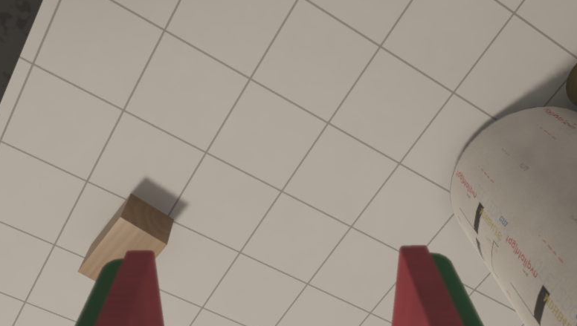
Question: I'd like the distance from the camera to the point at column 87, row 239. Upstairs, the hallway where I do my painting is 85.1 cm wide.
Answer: 25.1 cm from the camera.

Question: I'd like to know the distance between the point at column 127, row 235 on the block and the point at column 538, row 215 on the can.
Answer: About 16.2 cm apart.

